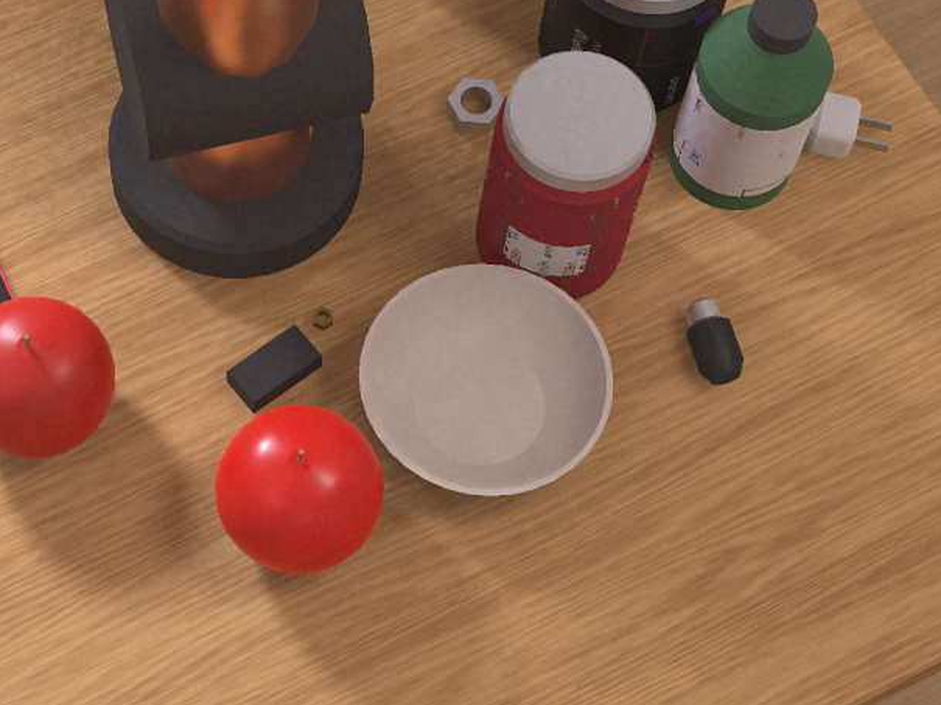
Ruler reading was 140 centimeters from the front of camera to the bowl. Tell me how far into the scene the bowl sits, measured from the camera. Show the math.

Distance ≈ 140.0 cm (your figure)
No estimate is needed, so the answer is 140.0 cm.
